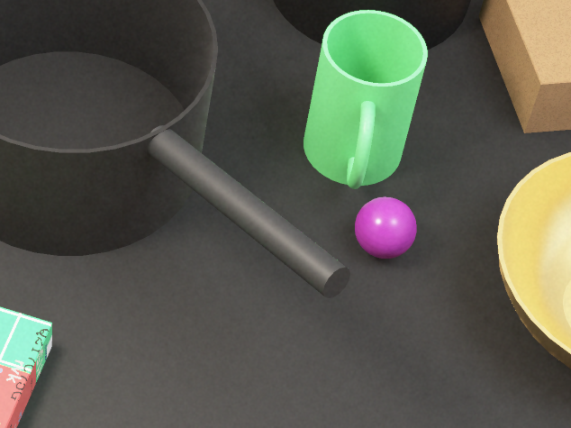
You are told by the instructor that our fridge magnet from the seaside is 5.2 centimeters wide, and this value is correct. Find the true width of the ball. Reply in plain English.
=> Somewhere near 4.2 centimeters.
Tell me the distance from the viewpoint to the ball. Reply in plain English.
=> The depth is 113.8 centimeters.
